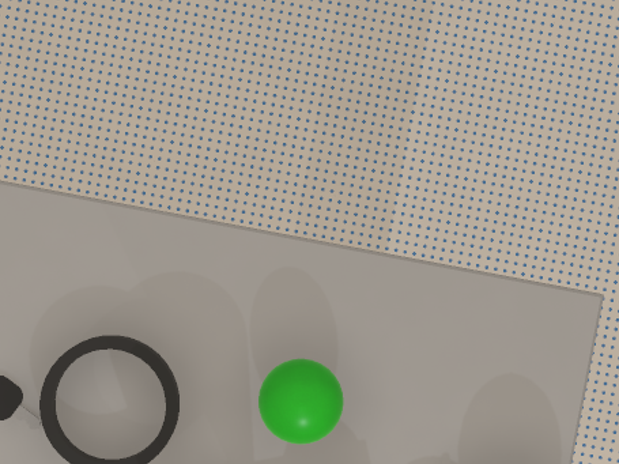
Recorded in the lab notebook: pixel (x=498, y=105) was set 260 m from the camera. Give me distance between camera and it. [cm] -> 260 m can't be right. It looks like about 261 cm.
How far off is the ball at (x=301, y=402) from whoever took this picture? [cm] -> I'd estimate 171 cm.
